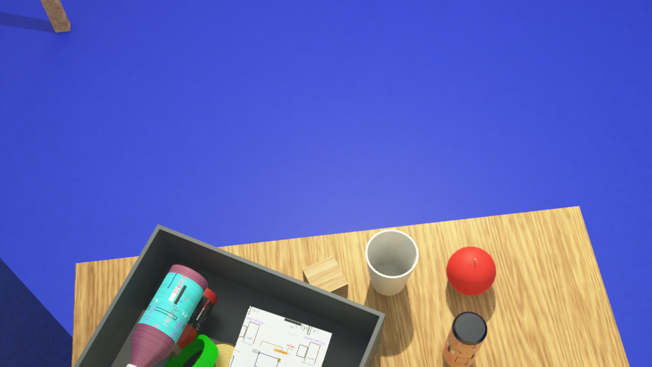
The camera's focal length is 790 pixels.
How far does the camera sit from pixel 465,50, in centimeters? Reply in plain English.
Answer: The distance from the camera to pixel 465,50 is 268.6 cm.
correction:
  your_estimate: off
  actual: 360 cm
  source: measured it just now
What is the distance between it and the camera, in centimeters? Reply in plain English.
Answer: The z-distance from the camera to pixel 465,50 is 360 cm.
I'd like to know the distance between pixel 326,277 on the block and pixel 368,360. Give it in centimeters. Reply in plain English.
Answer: Taking depth into account, pixel 326,277 on the block and pixel 368,360 are 22.9 cm apart.
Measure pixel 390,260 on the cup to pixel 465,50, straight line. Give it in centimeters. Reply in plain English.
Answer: A straight line from pixel 390,260 on the cup to pixel 465,50 would be 199 cm long.
